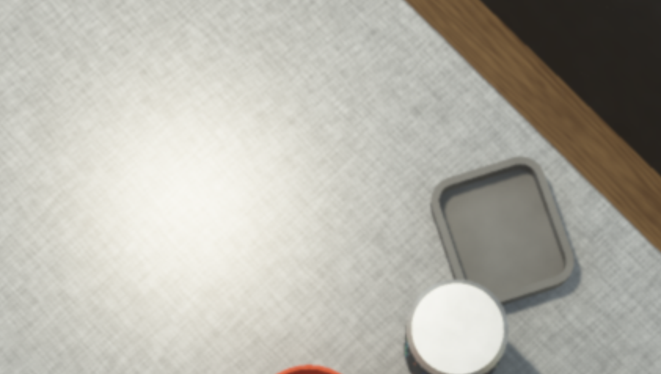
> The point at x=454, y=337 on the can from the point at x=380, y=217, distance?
Approximately 6.6 inches.
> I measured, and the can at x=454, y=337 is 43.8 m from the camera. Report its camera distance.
Roughly 43.8 inches. The 43.8 m figure must have the wrong number or unit.
